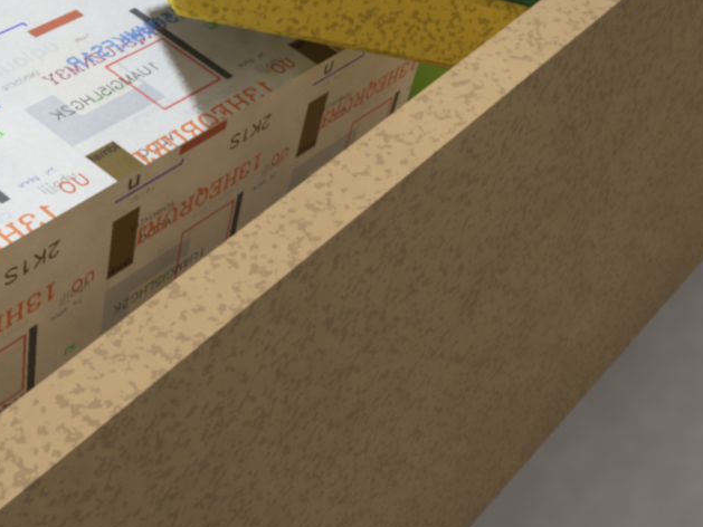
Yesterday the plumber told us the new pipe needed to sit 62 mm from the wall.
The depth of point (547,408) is 346 mm.
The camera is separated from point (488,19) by 286 mm.
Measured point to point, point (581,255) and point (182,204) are 93 mm apart.
